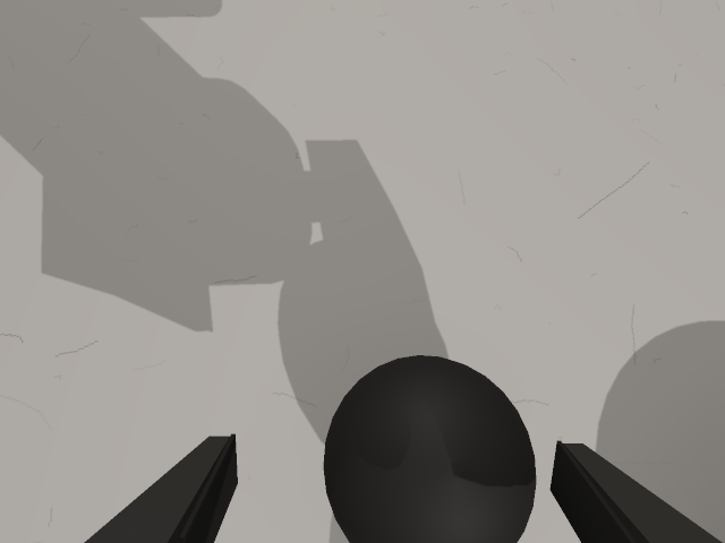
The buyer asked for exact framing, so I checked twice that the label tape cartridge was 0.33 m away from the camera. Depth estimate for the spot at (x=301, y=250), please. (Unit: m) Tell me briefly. About 0.176 m.
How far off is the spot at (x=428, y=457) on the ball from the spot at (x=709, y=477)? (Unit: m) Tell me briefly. Around 0.133 m.
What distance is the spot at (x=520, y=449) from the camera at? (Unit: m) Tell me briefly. Roughly 0.106 m.
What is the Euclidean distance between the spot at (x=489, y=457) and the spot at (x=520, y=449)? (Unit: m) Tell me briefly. Looks like 0.012 m.
